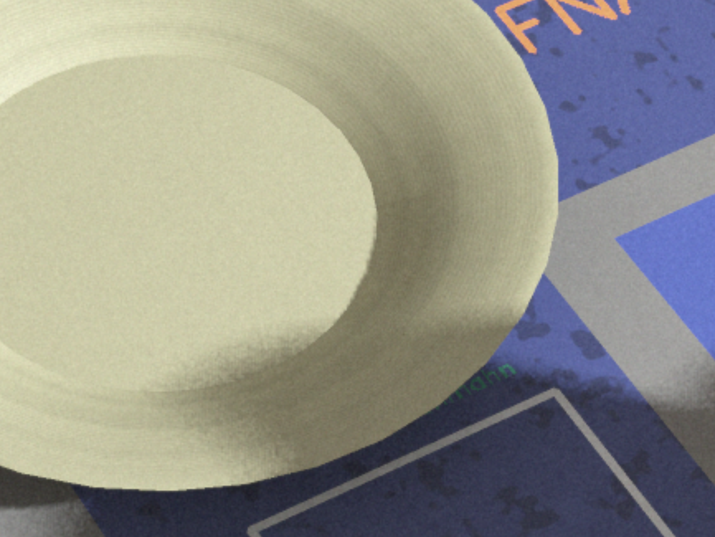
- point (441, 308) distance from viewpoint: 0.66 meters
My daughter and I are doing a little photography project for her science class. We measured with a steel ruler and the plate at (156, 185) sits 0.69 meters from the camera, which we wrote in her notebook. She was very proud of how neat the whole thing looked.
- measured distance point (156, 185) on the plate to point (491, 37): 0.07 meters
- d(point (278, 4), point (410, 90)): 0.03 meters
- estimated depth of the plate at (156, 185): 0.69 meters
